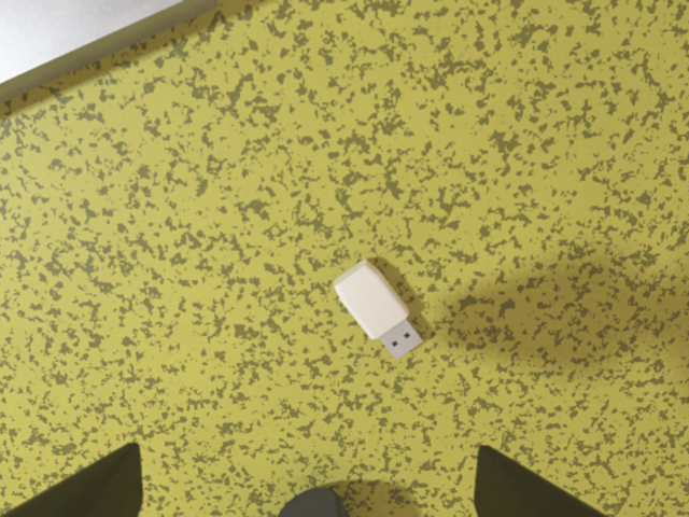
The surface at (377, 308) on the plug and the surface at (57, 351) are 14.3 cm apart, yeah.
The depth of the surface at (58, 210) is 22.5 cm.
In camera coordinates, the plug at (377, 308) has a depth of 23.5 cm.
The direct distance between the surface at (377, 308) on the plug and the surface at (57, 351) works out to 14.3 cm.
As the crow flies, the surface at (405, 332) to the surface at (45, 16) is 18.7 cm.
